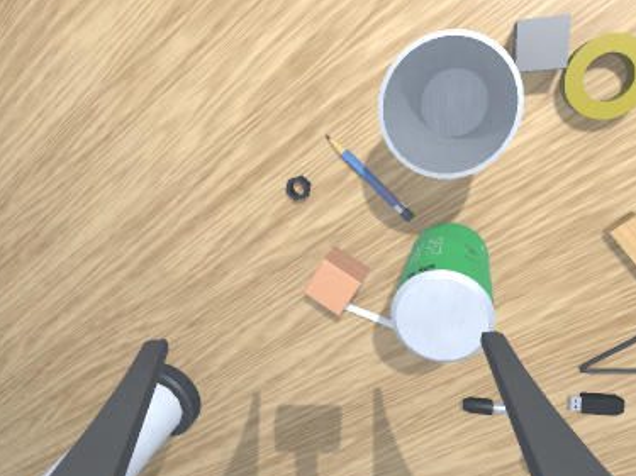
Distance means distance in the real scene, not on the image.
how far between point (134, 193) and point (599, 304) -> About 0.444 m.
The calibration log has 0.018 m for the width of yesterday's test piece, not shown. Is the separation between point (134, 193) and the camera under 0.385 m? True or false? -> False.
